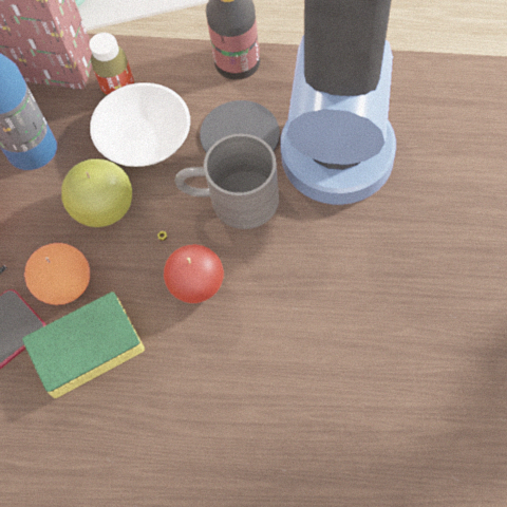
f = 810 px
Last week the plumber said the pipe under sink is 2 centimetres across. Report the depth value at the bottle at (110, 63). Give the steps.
True size ≈ 6.8 cm
Endpoints: (99, 34), (119, 88)
Size in pixels = √((119 - 99)² + (88 - 34)²) = 58 px
Depth = focal length × true size / size in pixels = 810 × 6.8 / 58 = 95.0 cm
